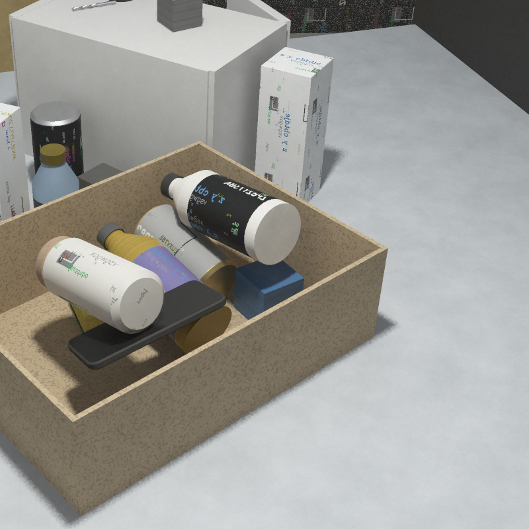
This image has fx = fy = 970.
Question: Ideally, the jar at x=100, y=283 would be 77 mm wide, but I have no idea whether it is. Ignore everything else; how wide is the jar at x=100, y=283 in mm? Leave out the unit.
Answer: 61

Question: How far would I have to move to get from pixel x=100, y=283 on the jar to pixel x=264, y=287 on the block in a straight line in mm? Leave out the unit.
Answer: 226

